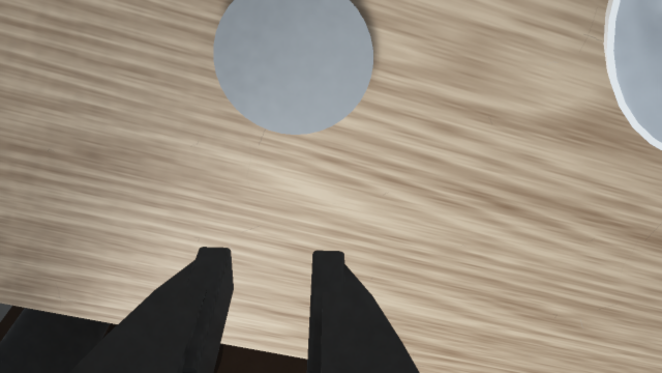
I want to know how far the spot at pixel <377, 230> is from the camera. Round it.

0.33 meters.

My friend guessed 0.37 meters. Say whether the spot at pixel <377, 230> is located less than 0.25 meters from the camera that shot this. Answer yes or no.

No.

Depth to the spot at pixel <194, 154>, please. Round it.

0.3 meters.

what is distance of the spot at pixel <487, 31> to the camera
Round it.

0.27 meters.

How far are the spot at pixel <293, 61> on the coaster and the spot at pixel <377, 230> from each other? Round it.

0.13 meters.

